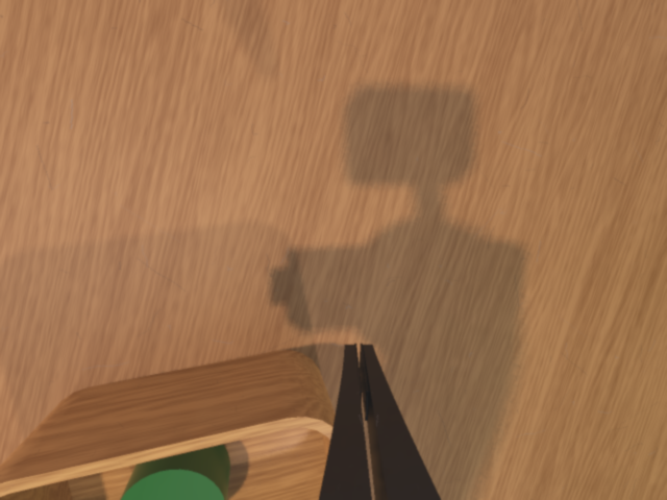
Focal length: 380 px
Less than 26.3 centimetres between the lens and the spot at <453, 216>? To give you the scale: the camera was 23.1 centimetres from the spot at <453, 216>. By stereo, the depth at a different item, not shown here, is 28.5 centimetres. yes
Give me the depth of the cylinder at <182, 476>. about 18.2 centimetres
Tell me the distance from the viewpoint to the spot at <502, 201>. about 23.6 centimetres
